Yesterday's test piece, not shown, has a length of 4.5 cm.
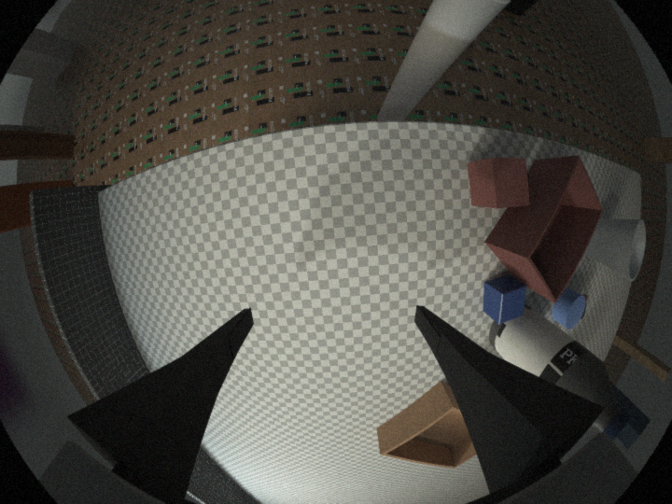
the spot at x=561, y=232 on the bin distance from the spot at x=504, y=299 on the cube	11.2 cm.
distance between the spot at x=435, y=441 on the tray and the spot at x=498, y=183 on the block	38.8 cm.
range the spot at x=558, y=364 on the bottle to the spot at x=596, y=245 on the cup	18.6 cm.
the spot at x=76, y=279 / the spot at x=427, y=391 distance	46.5 cm.
